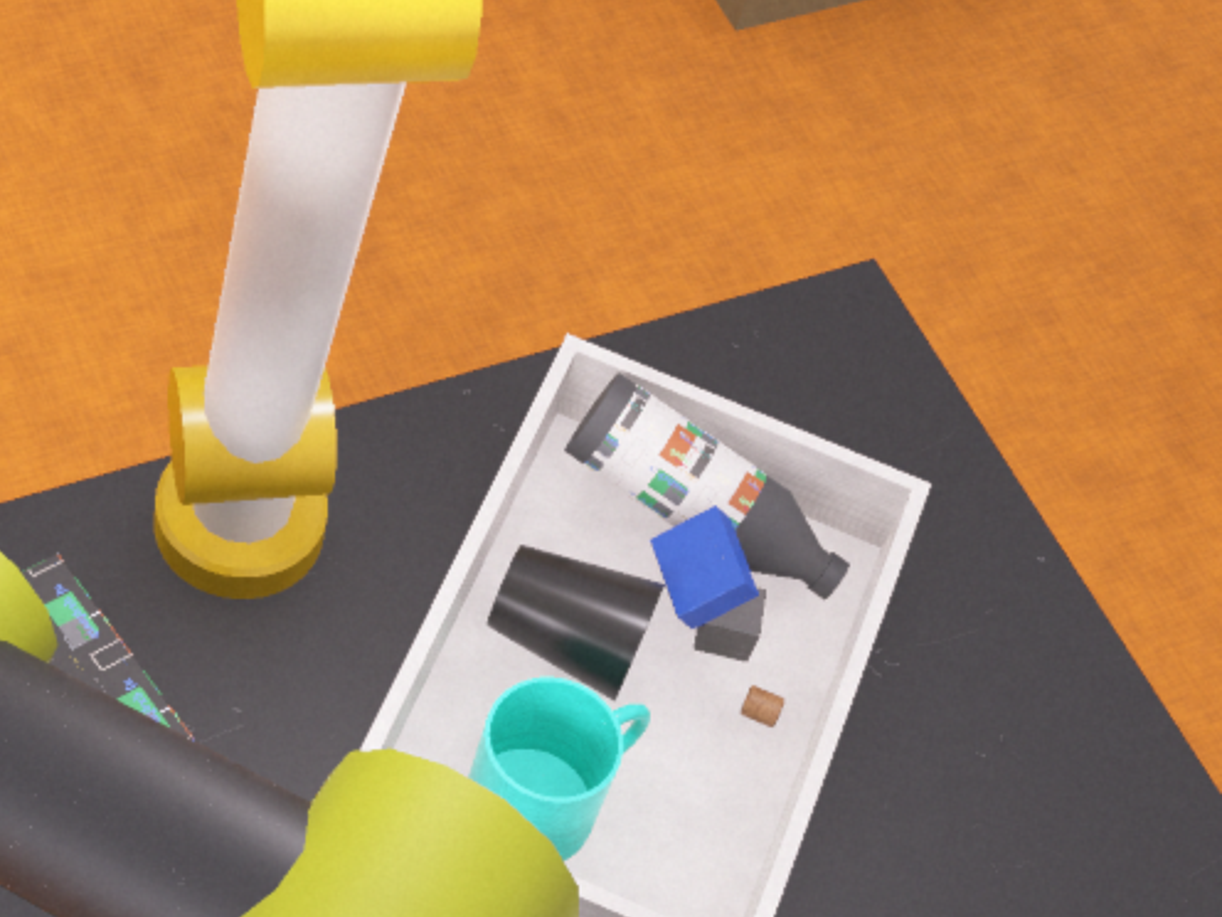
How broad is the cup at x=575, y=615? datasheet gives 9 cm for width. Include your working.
Real size ≈ 9.0 cm (given)
No estimate is needed, so the answer is 9.0 cm.
